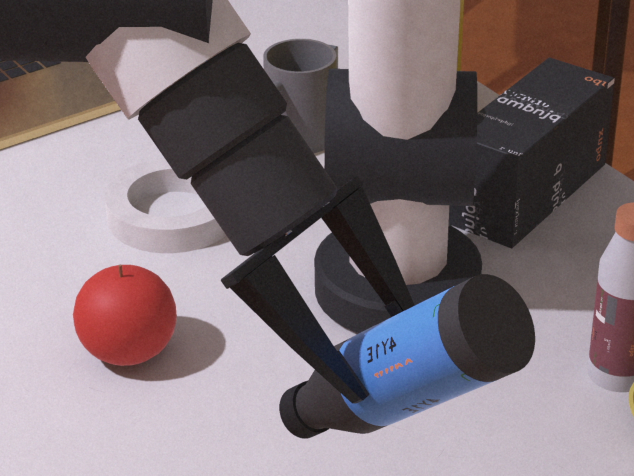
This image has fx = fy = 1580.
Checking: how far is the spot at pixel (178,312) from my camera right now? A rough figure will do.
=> 125 centimetres
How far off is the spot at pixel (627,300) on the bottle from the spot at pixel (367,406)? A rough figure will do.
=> 37 centimetres
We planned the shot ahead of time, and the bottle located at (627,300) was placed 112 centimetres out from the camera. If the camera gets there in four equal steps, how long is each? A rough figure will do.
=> 28 centimetres
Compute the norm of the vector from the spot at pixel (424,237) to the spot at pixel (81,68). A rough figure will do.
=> 51 centimetres
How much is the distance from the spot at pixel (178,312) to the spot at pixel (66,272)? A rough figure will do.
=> 11 centimetres
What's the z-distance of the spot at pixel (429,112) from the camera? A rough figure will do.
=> 113 centimetres
